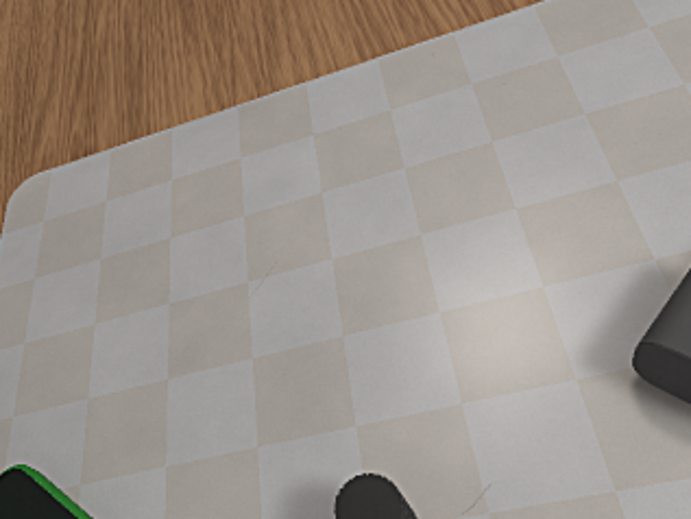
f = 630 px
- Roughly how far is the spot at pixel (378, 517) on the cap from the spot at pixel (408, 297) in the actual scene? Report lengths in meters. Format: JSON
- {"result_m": 0.091}
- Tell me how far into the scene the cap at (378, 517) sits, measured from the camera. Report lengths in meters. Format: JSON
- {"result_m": 0.162}
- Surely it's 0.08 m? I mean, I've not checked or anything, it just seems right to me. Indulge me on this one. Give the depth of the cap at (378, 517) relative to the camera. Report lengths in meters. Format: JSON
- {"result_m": 0.162}
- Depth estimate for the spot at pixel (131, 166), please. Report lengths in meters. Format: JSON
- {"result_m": 0.32}
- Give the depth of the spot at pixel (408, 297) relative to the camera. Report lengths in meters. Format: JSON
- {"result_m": 0.234}
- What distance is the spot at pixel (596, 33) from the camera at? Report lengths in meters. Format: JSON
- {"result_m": 0.285}
